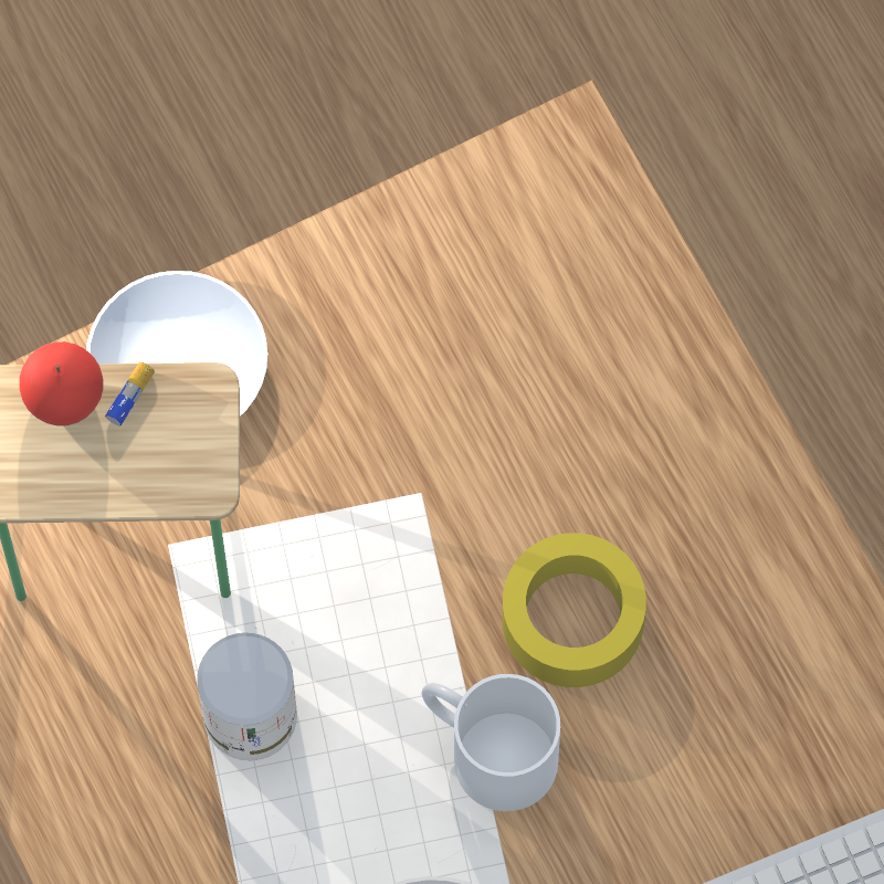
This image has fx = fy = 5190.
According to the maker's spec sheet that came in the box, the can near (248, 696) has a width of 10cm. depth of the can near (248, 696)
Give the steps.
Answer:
Actual size = 10.0 cm (from the question)
Edge pixels: (200, 702), (294, 690)
Size in the image = √((294 - 200)² + (702 - 690)²) = 95 px
Distance = focal length · actual size / size in the image = 5190 · 10.0 / 95 = 546.3 cm
